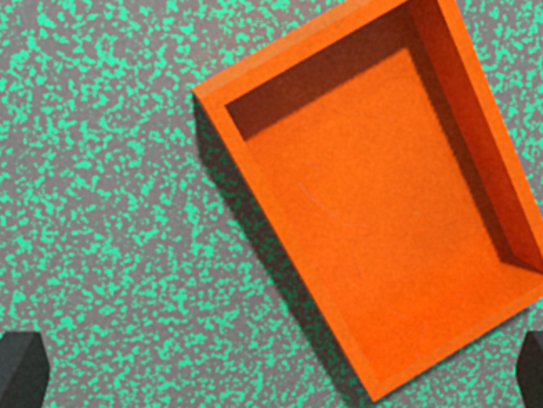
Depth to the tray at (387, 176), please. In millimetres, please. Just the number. 207
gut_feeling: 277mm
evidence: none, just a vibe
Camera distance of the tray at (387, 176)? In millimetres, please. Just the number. 207
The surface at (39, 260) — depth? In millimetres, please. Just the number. 194
